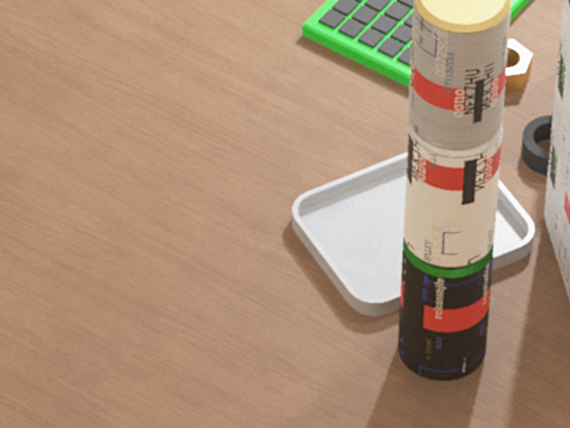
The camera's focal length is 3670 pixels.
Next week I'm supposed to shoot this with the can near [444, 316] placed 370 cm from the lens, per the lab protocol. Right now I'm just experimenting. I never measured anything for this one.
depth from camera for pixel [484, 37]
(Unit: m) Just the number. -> 2.46
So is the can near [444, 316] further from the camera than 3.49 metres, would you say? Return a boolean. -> False
